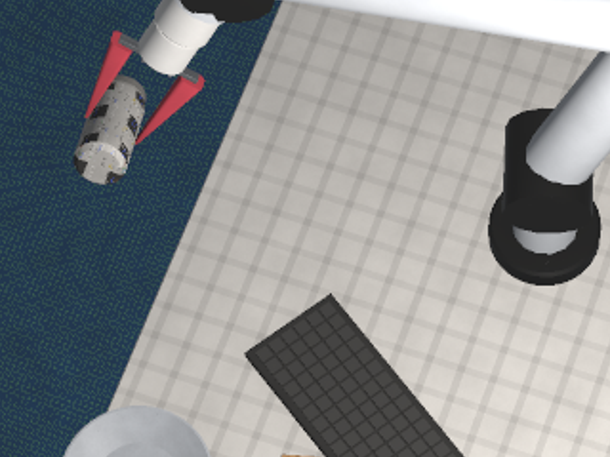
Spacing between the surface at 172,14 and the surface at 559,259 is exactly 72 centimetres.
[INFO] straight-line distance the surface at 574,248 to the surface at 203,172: 120 centimetres
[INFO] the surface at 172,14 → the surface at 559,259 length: 72 centimetres
